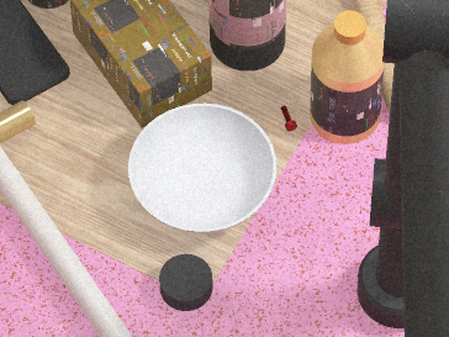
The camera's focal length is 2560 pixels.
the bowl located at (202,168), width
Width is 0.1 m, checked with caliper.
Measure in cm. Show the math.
Physical size = 10.0 cm (as stated)
So the width is 10.0 cm.
